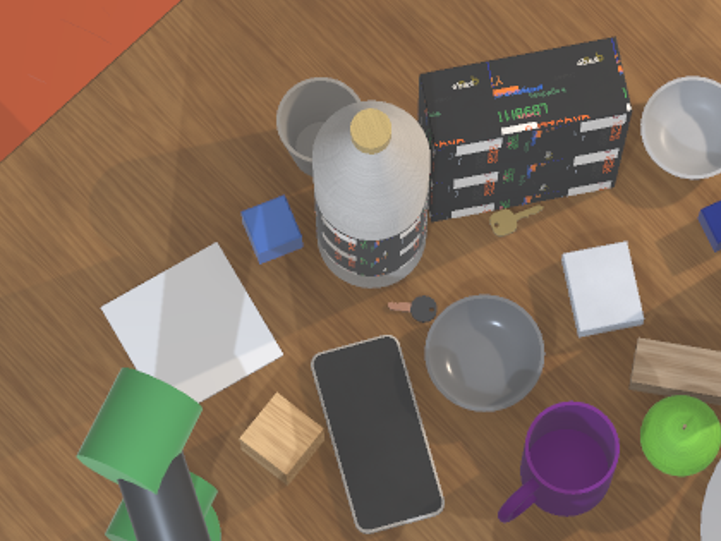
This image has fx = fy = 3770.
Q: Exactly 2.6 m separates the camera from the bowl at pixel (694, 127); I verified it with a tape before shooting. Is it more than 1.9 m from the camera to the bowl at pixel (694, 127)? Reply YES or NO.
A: YES.
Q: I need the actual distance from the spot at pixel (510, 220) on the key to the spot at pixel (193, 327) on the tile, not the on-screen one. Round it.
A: 0.2 m.
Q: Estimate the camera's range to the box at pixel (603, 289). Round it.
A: 2.6 m.
